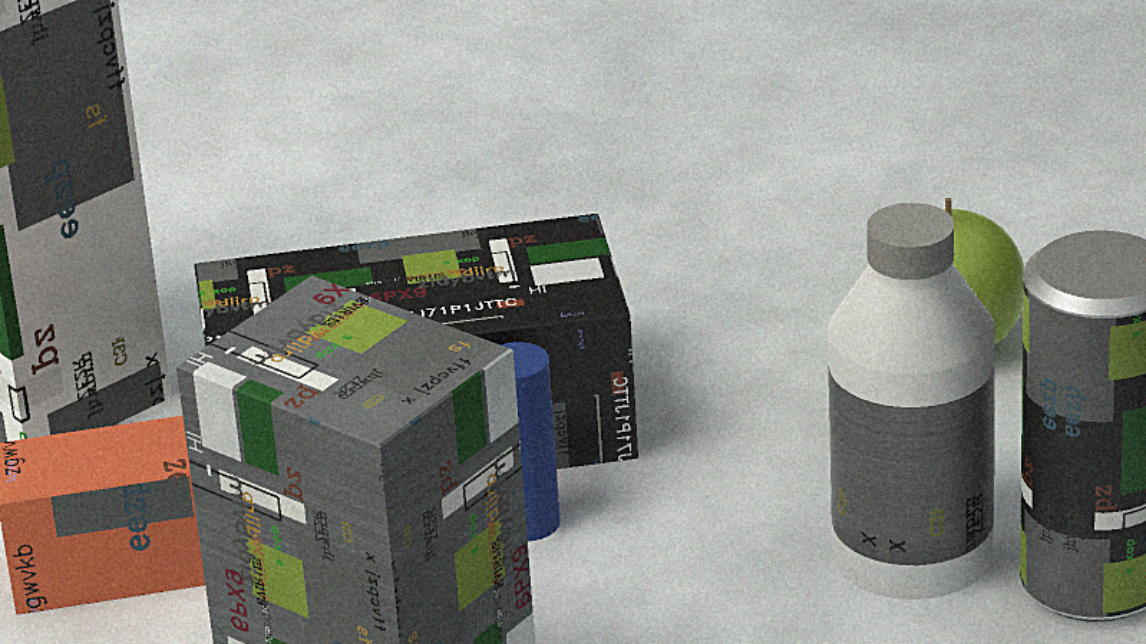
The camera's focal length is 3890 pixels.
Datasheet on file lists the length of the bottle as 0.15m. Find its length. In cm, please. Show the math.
Real size ≈ 15.0 cm, as given
There's nothing to calculate: the length is 15.0 cm.
